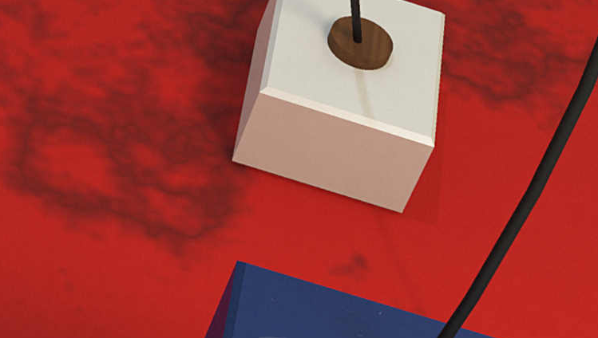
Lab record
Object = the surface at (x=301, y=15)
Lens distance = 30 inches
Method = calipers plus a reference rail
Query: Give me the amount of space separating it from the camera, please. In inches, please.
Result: 30 inches
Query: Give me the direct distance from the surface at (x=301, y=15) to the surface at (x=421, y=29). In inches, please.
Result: 1.9 inches
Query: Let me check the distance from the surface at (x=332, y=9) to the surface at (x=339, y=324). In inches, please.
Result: 10.9 inches
